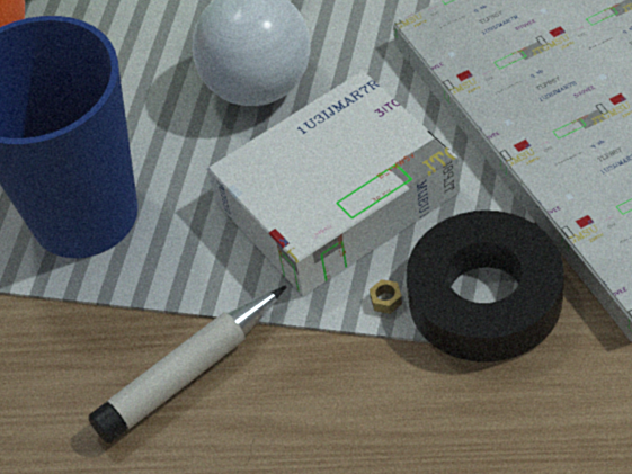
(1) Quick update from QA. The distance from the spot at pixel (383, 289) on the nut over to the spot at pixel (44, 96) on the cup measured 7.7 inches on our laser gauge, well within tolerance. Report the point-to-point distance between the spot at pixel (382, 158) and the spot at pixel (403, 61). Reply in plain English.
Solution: I get 3.8 inches.
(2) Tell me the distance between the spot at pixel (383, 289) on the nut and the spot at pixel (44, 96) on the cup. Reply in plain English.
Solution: It comes to 7.7 inches.
